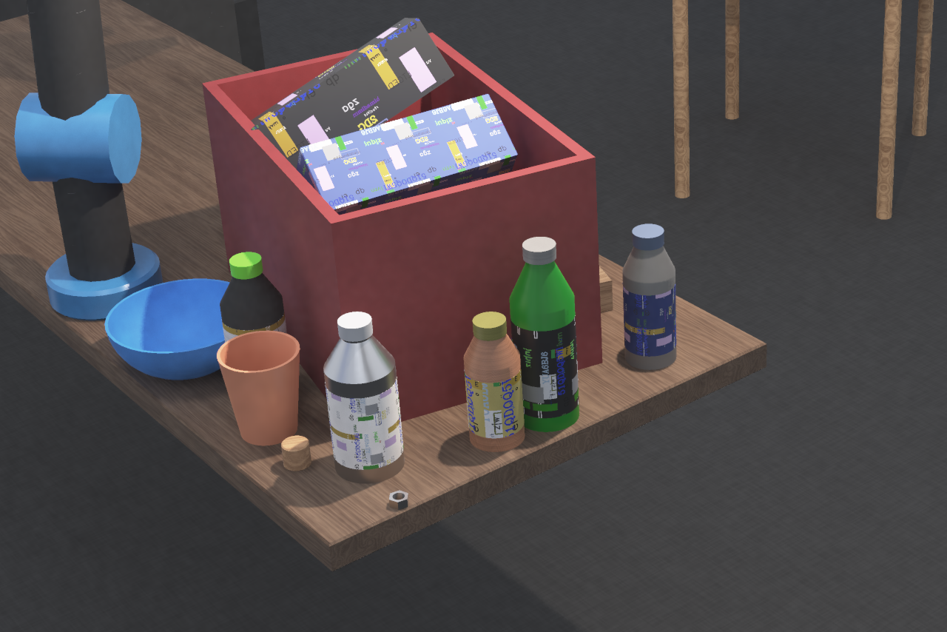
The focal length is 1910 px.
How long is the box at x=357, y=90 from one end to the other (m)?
0.19 metres.

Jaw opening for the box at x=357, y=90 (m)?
0.07 metres.

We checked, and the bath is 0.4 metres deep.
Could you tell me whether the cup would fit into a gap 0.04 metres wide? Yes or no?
No.

